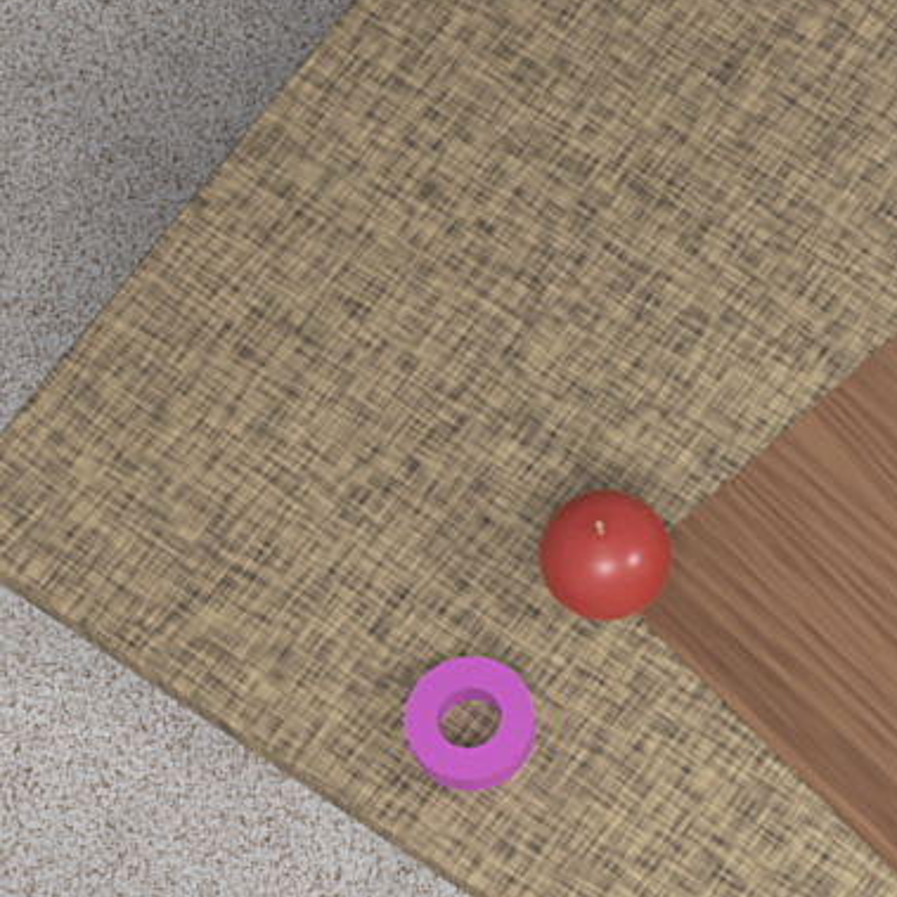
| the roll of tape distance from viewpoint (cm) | 255 |
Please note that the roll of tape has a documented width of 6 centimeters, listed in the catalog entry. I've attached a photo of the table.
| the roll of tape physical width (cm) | 6 |
